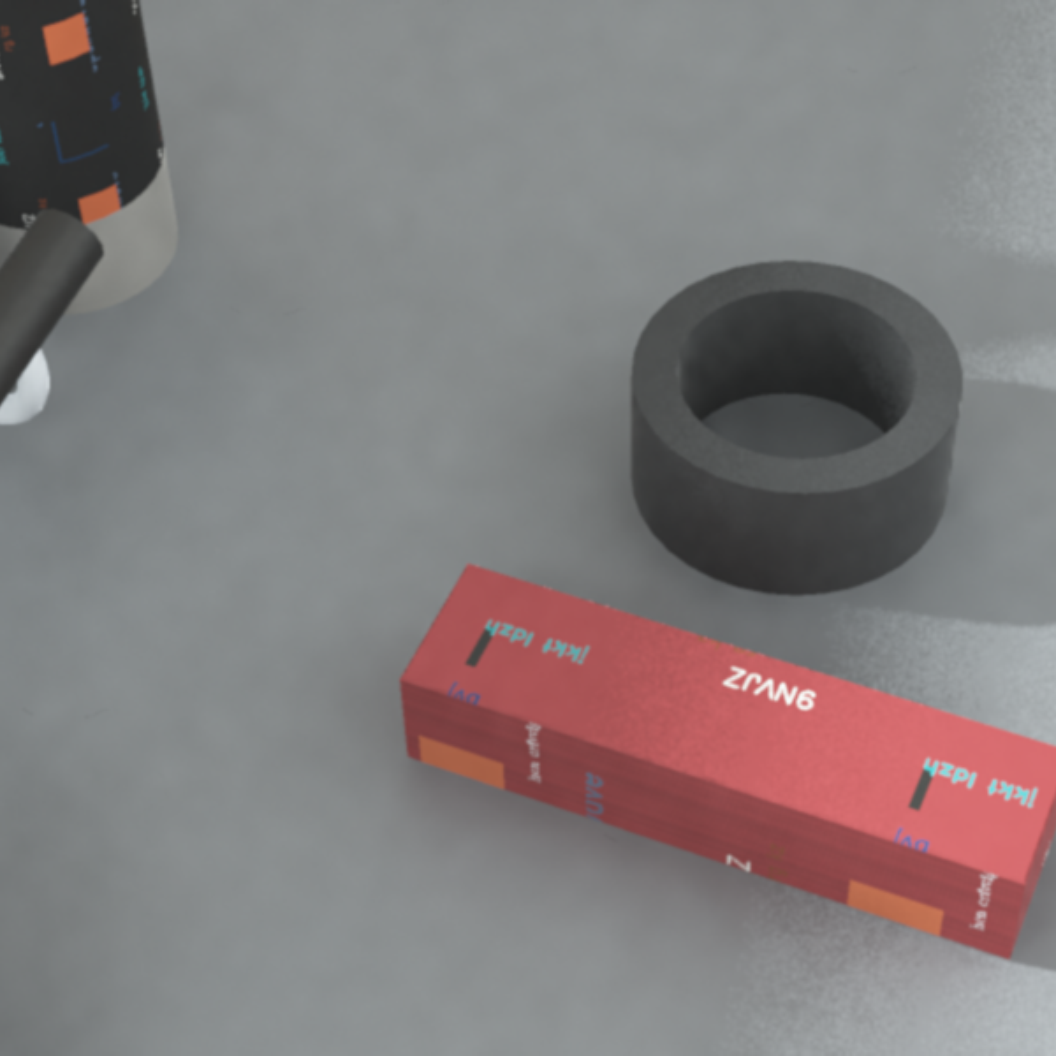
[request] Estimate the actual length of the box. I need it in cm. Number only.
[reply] 18.9
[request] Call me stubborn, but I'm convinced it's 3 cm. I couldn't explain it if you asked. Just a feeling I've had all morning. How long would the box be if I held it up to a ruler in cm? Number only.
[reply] 18.9
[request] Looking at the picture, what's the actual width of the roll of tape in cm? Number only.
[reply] 10.1
